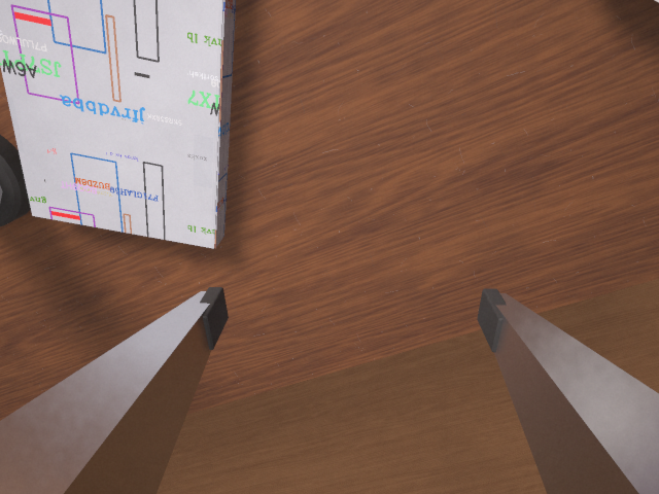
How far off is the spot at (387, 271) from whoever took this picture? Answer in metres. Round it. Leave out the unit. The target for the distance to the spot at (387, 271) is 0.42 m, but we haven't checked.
0.36
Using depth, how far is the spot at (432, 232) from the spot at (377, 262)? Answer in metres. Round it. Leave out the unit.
0.06
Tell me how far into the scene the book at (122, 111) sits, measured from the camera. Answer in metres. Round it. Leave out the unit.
0.28
